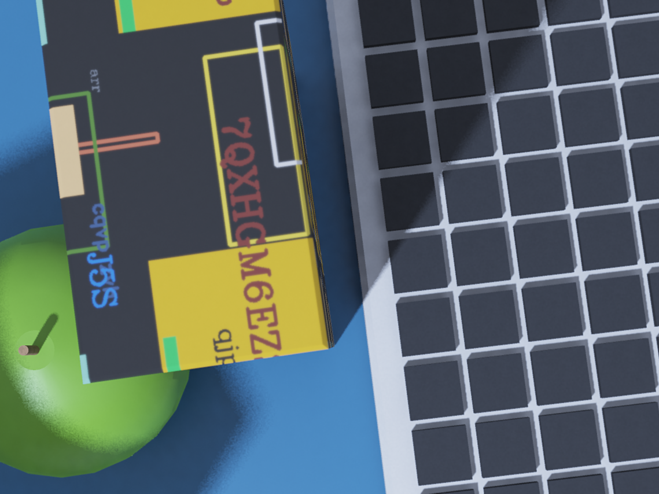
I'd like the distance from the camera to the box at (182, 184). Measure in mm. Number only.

175

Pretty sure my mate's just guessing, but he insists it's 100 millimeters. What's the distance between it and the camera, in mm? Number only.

175

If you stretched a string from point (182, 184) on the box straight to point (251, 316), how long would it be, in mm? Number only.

24

